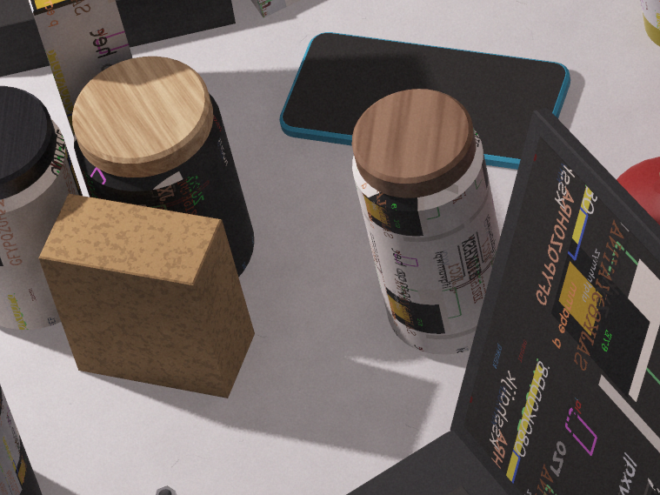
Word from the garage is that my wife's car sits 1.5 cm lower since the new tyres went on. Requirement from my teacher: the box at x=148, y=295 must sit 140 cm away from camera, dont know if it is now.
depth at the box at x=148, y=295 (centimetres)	186
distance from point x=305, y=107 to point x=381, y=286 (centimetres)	16
